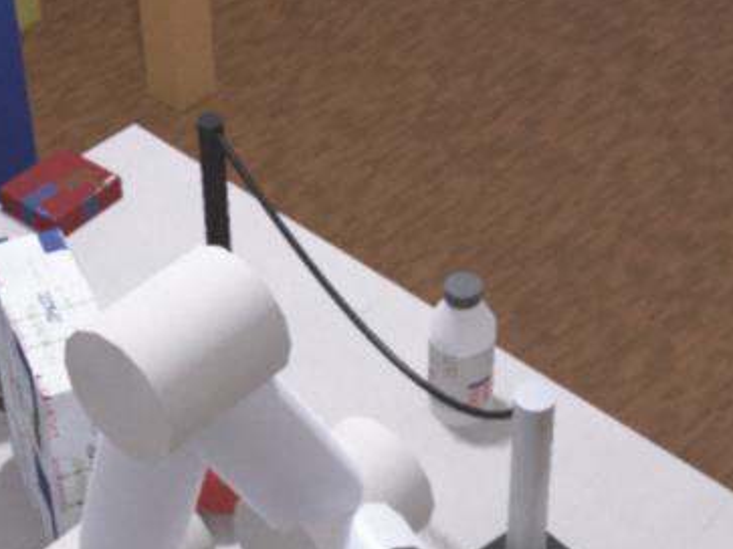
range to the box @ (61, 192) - 1.91 m
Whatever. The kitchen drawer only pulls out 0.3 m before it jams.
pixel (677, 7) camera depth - 3.24 m
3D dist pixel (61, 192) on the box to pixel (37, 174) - 0.04 m
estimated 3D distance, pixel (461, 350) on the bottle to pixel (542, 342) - 1.02 m
